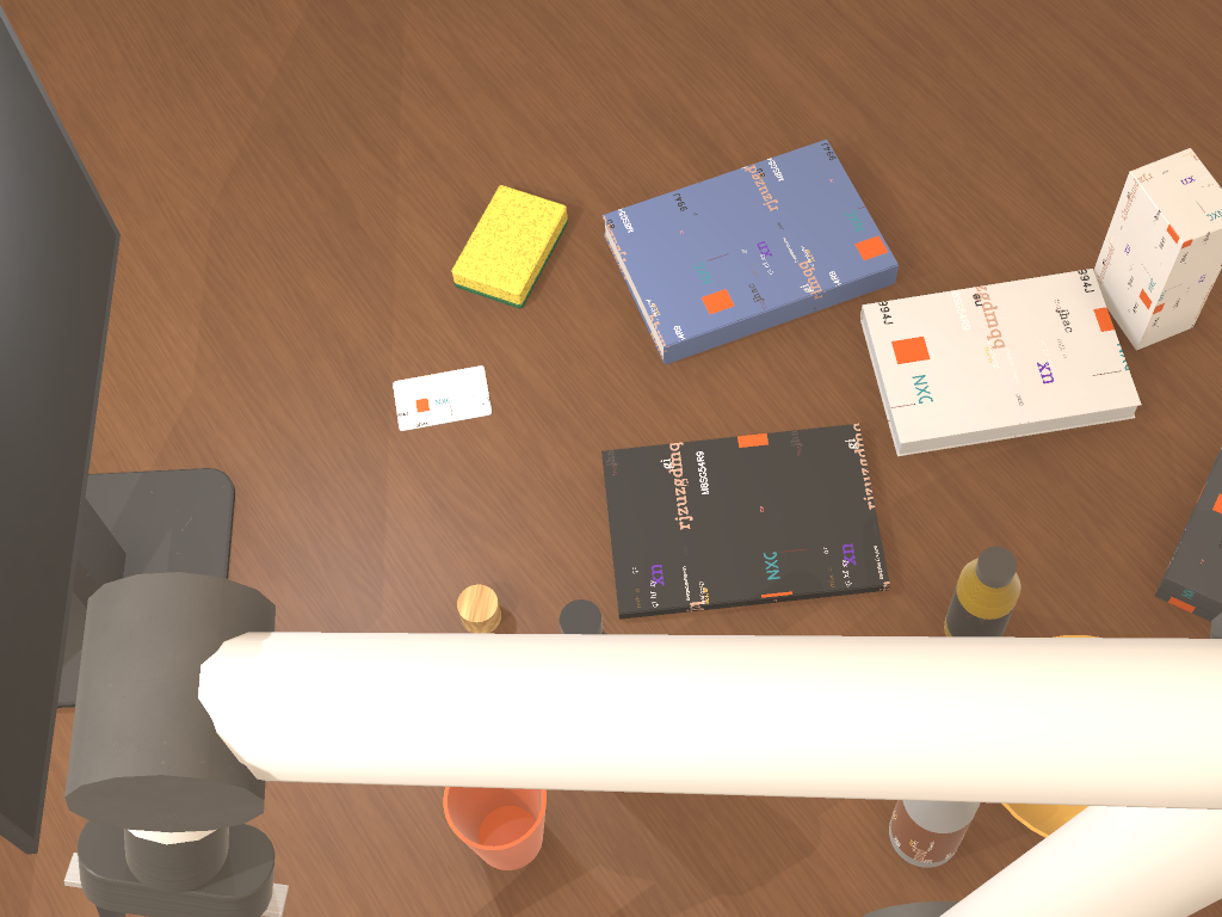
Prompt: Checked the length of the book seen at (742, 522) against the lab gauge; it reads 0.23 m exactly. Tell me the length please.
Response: 0.23 m end to end.

